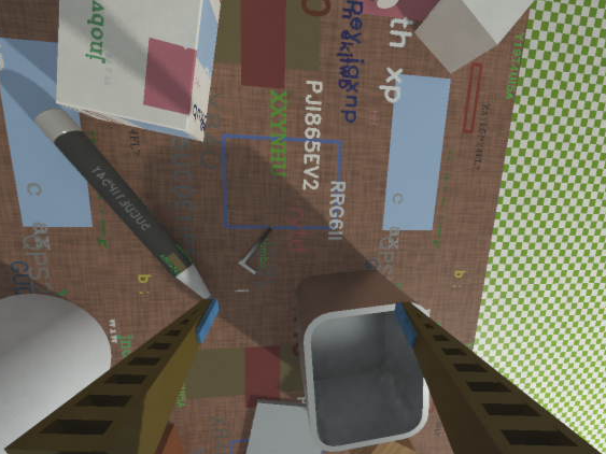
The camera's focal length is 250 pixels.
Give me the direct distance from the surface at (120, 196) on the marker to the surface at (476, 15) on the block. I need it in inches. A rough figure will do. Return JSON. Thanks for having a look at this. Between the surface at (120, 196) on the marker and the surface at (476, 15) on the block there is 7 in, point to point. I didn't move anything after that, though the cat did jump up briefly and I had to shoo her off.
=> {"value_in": 7}
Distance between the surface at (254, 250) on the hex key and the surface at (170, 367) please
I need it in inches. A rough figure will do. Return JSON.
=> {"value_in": 3}
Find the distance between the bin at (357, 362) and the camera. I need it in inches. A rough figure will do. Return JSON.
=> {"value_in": 6}
